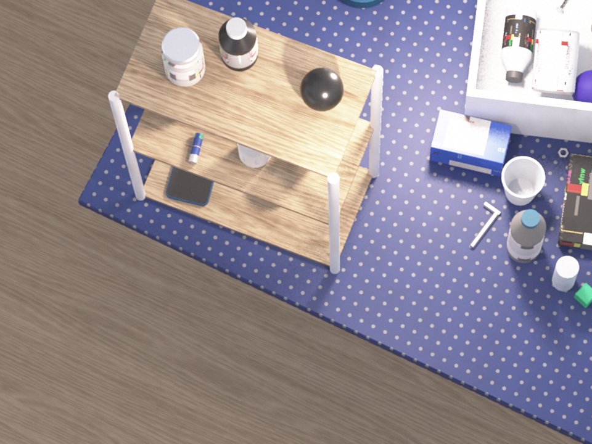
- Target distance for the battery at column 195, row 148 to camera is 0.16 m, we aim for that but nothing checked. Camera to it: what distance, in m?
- Estimated at 4.12 m.
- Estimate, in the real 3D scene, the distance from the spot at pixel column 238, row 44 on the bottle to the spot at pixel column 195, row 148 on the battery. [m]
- They're about 0.35 m apart.
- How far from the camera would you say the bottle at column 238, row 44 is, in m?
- Looks like 3.8 m.
